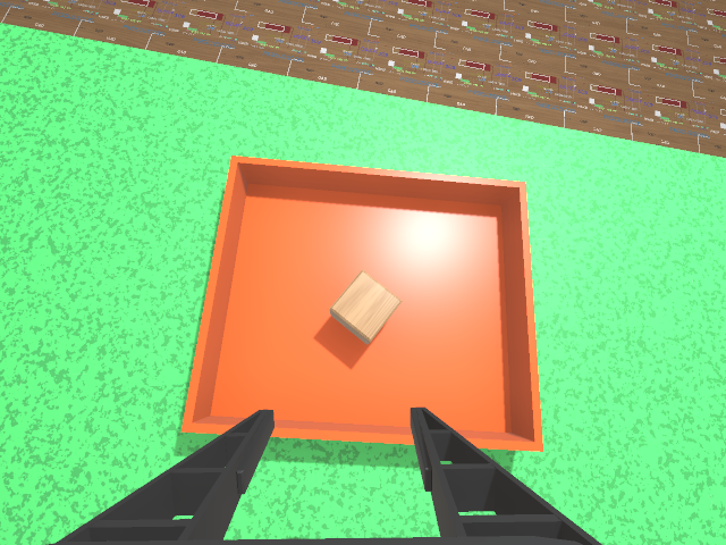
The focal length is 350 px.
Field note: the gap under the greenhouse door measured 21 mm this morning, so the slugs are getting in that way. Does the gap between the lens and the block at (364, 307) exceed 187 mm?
Yes.
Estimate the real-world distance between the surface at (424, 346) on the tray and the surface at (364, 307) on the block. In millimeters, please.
68
